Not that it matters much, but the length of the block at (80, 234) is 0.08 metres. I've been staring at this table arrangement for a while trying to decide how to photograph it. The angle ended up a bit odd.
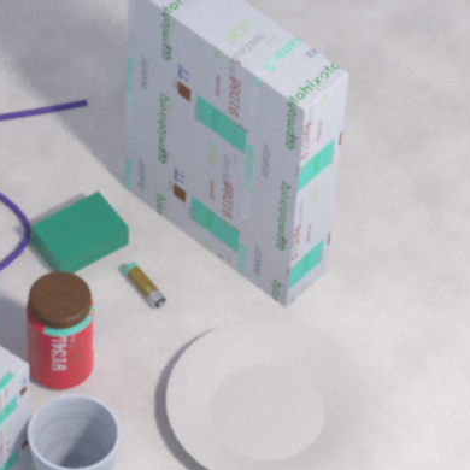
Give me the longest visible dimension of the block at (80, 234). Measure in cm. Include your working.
True size = 8.0 cm (as stated)
No estimate is needed, so the answer is 8.0 cm.
